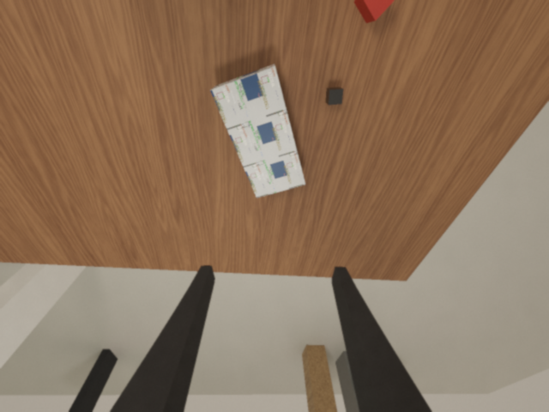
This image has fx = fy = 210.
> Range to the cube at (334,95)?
31.6 centimetres
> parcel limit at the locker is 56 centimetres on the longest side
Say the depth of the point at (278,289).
177.3 centimetres
